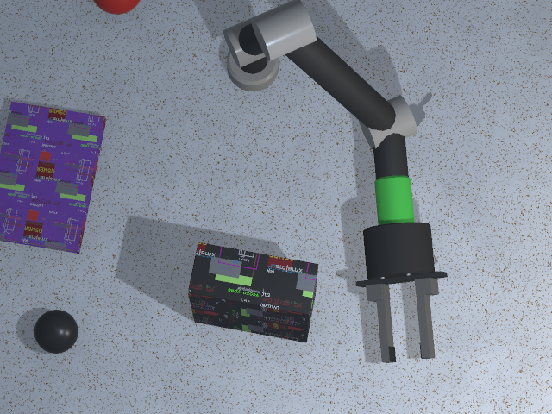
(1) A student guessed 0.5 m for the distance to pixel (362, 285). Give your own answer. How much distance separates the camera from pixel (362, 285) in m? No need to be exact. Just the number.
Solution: 2.3
